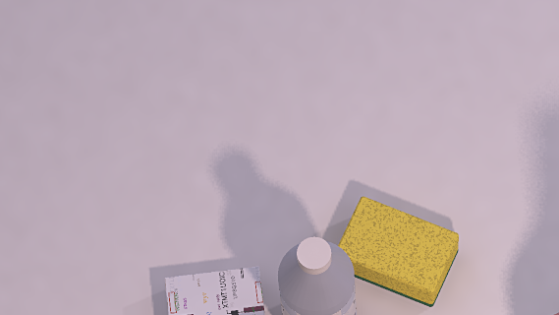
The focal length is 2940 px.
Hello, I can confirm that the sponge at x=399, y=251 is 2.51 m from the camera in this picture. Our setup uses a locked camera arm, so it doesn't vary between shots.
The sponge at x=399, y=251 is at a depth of 2.51 m.
